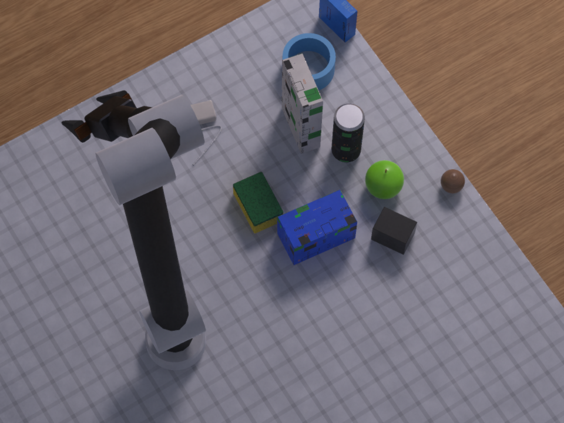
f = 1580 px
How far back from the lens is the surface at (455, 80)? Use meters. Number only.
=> 3.59
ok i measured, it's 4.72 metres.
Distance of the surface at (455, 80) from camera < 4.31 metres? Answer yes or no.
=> No.
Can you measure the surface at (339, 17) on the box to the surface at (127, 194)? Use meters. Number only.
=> 1.15
